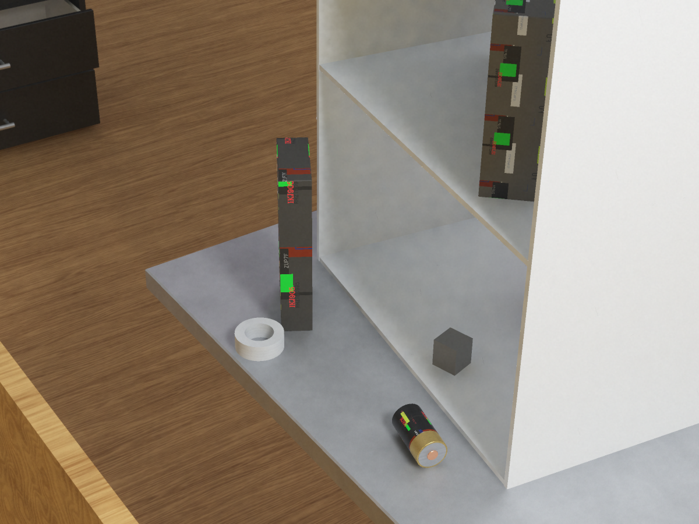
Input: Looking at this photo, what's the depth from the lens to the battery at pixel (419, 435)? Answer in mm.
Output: 1254
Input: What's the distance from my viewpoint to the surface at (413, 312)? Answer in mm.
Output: 1466
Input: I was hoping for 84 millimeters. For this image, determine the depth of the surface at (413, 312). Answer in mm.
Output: 1466
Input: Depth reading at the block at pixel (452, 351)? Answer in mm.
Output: 1358
